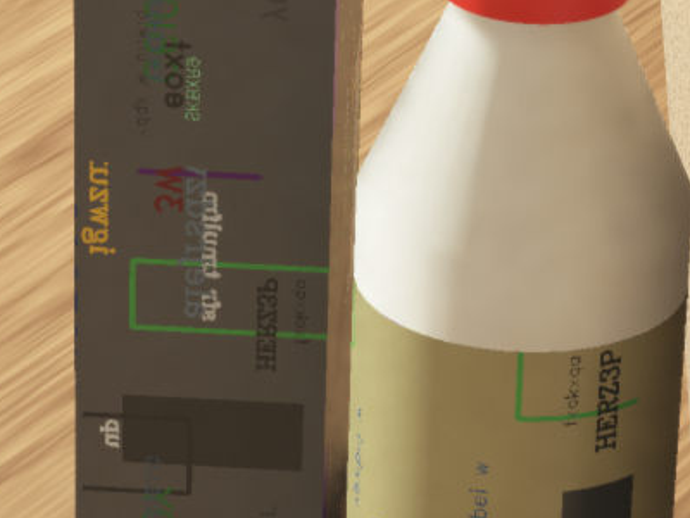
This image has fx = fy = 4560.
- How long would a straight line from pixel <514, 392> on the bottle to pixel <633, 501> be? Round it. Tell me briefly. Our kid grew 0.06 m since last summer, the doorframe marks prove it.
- They're about 0.03 m apart.
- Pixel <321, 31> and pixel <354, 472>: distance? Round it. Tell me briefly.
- Around 0.07 m, point to point.
